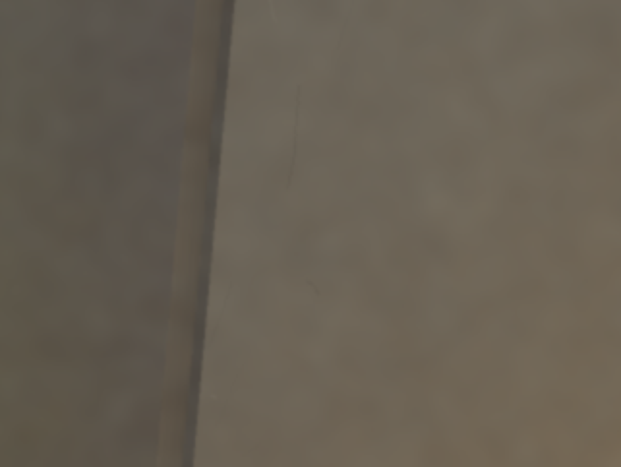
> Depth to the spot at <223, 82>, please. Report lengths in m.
0.86
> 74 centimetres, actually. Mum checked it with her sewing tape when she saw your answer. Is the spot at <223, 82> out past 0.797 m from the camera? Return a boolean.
false
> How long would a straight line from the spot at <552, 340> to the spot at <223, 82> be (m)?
0.137
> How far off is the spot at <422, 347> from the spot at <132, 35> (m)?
0.109
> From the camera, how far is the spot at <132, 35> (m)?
0.744
